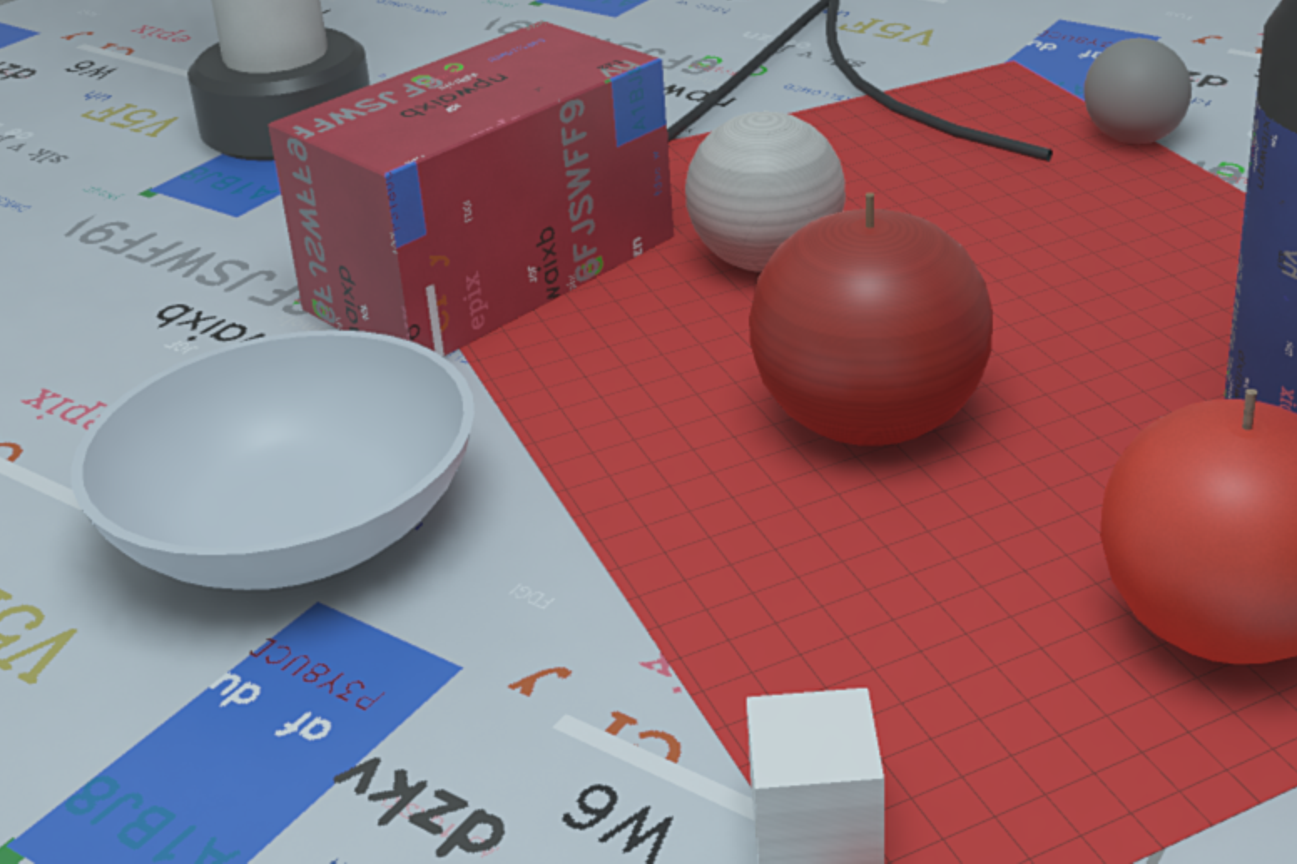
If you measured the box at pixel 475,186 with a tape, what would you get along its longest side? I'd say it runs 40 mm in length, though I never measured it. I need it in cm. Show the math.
Depth: about 59.7 cm
Edge pixels: (294, 263), (666, 123)
Size in the image = sqrt((666 - 294)^2 + (263 - 123)^2) = 397 px
Focal length: about 1710 px
Physical size = depth * size in the image / focal length = 59.7 * 397 / 1710 = 13.9 cm
